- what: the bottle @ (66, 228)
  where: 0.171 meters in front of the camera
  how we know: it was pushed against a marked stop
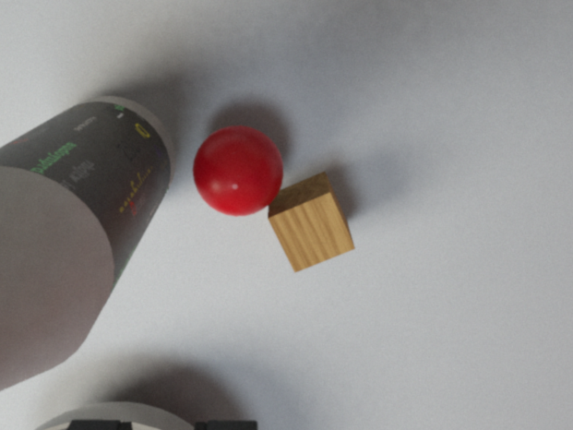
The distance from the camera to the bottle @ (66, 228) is 0.171 meters.
